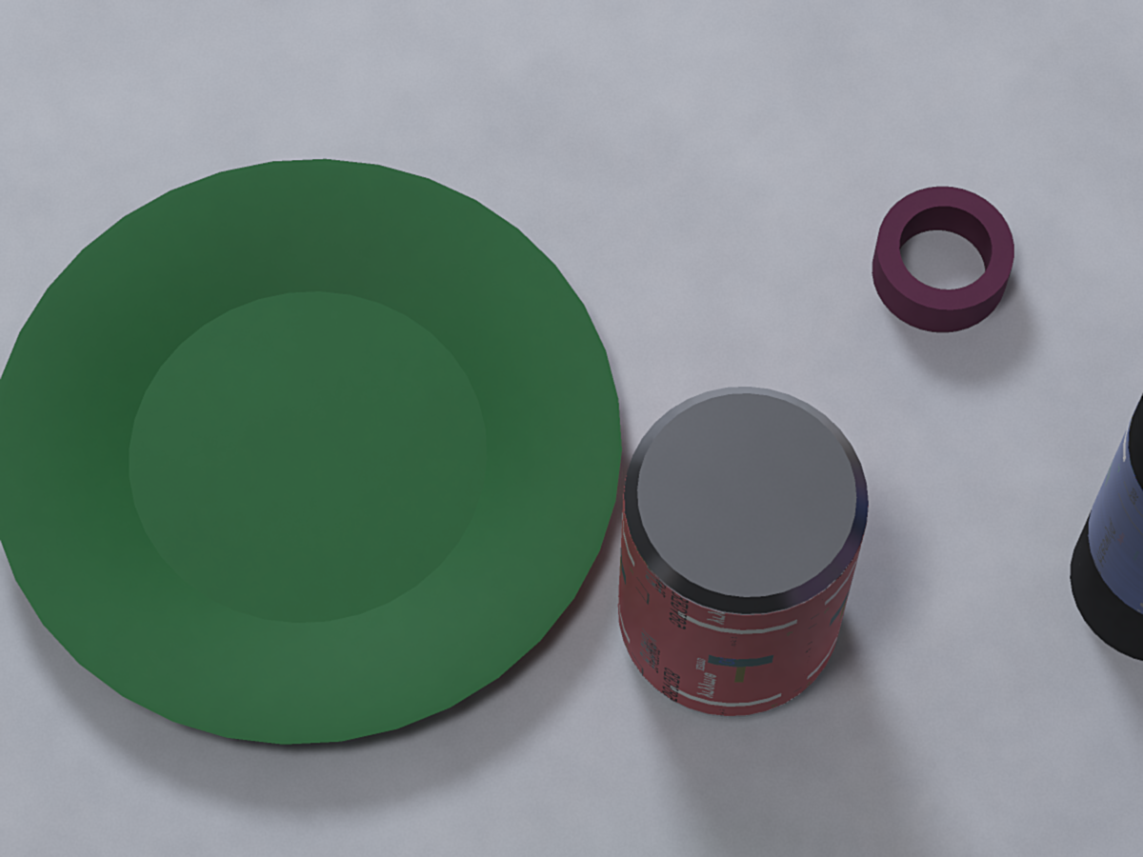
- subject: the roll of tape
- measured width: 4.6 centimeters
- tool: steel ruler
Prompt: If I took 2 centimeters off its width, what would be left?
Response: Going by the figure you gave, it's 2.6 centimeters.

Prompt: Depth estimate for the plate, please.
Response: The depth is 103.4 centimeters.

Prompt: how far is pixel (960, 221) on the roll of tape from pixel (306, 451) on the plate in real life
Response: It comes to 24 centimeters.

